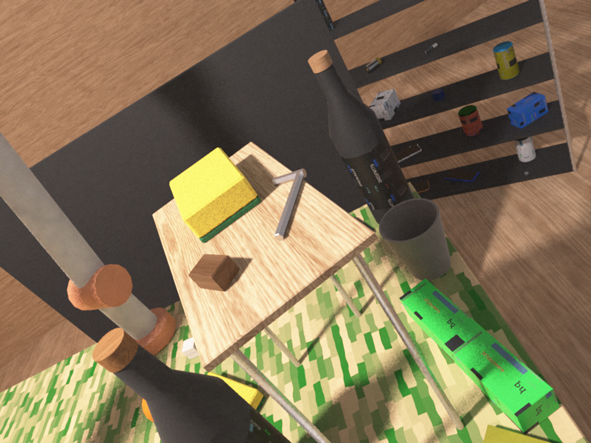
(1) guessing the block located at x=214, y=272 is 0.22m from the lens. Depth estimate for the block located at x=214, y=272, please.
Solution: 0.323m
